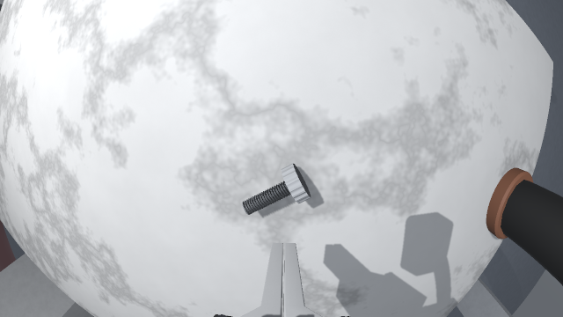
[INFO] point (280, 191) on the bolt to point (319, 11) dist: 14.1 cm
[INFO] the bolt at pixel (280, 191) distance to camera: 16 cm
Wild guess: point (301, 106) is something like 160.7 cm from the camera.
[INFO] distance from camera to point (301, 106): 16.3 cm
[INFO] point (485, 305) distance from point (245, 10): 150.4 cm
